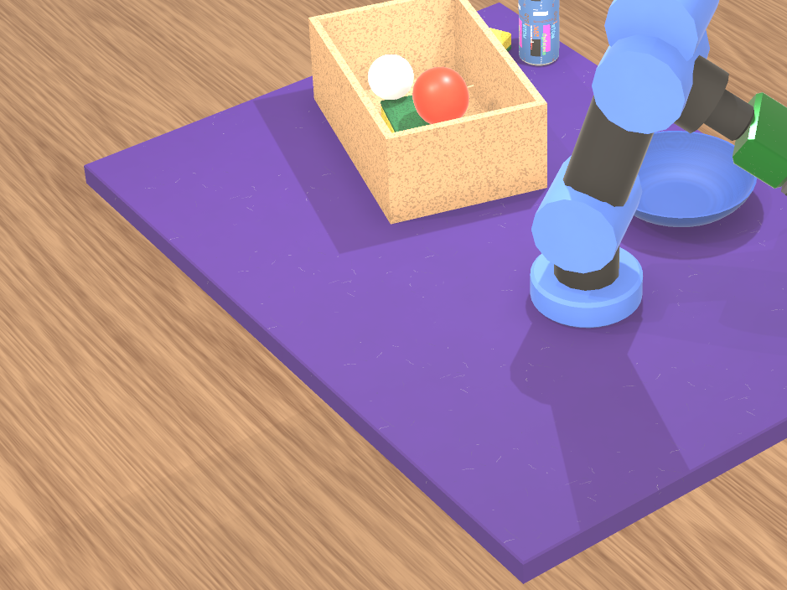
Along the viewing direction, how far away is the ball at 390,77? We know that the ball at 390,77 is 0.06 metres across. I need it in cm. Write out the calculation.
Actual span = 6.0 cm (as stated)
Edges: (368, 77), (413, 77)
Span in pixels = 413 − 368 = 45 px
Focal length ≈ 2210 px
Distance = focal length × actual span / span in pixels = 2210 × 6.0 / 45 = 294.7 cm
